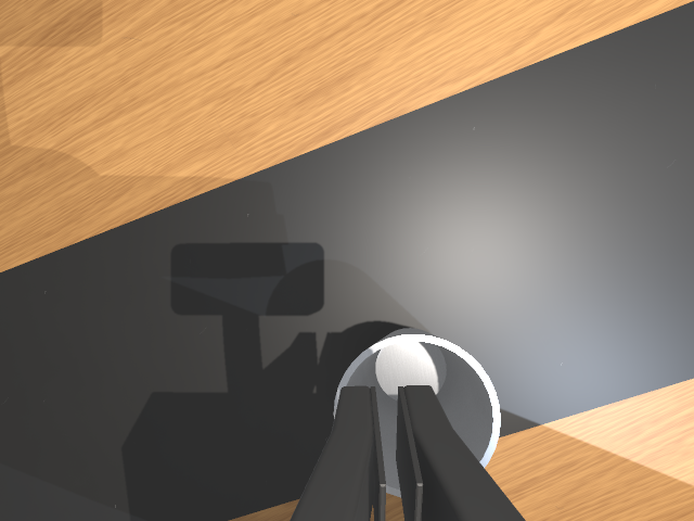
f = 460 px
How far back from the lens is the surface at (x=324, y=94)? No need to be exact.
roughly 29 cm
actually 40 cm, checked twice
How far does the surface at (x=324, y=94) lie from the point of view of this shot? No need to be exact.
40 cm
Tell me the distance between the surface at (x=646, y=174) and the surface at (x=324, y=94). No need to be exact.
roughly 27 cm
